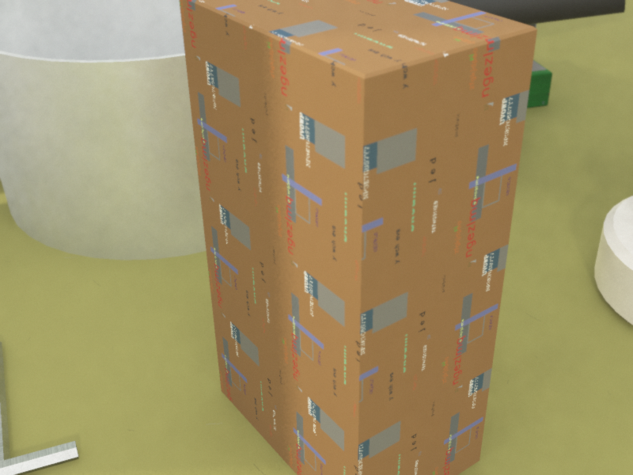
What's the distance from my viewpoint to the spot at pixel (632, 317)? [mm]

~375 mm

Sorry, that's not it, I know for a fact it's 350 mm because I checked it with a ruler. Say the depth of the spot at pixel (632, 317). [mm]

350 mm

